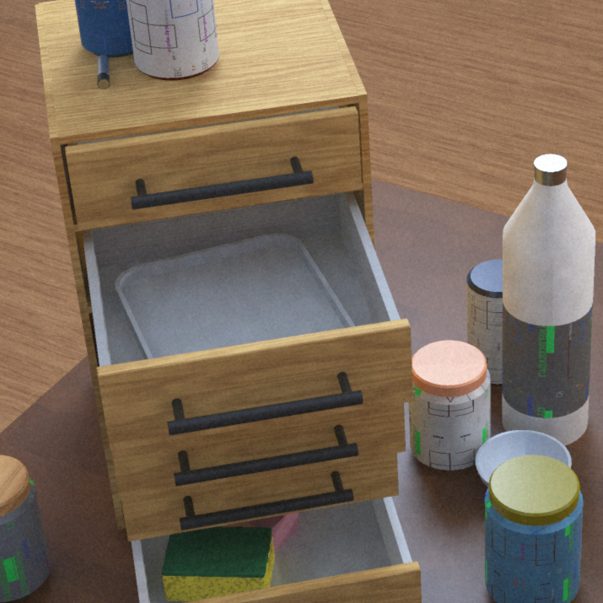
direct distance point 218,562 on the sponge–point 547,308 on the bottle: 1.3 feet
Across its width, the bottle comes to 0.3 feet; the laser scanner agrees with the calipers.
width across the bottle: 0.3 feet
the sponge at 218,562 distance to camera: 5.6 feet
